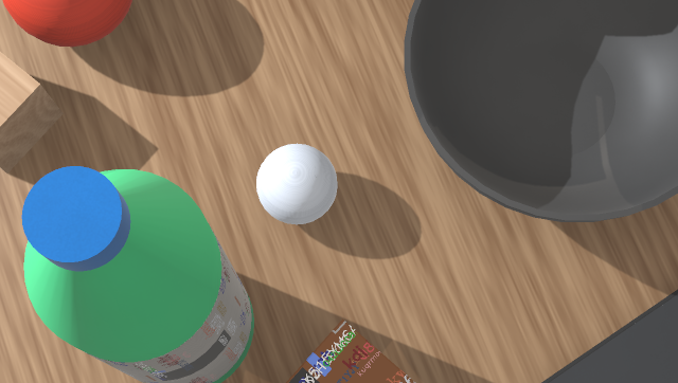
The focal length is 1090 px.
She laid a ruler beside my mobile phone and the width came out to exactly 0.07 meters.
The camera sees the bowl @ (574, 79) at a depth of 0.57 meters.
